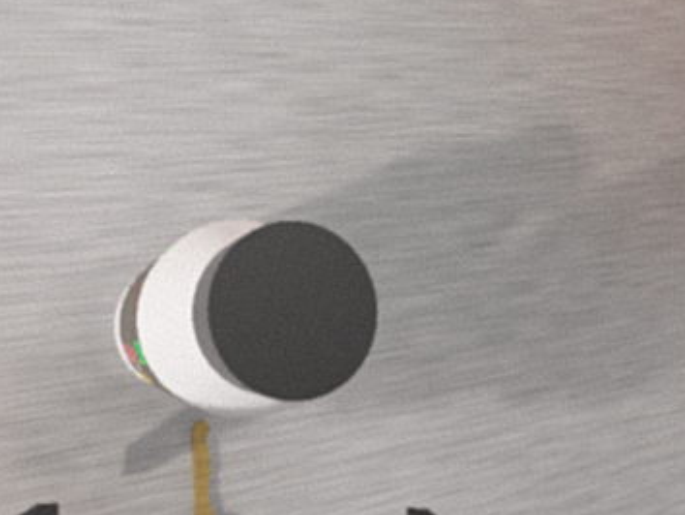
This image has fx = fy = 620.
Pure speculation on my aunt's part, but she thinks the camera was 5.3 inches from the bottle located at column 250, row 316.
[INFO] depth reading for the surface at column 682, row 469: 11 inches
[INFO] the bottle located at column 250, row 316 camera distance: 3.9 inches
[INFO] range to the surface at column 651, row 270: 11.3 inches
